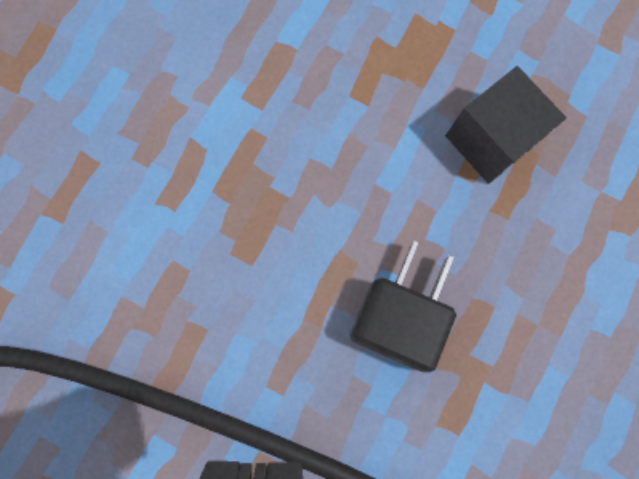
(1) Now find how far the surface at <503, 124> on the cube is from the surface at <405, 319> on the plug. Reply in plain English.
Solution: It comes to 71 mm.
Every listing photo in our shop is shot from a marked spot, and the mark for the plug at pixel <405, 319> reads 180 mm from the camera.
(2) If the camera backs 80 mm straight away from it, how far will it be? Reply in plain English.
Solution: That would be 260 mm.
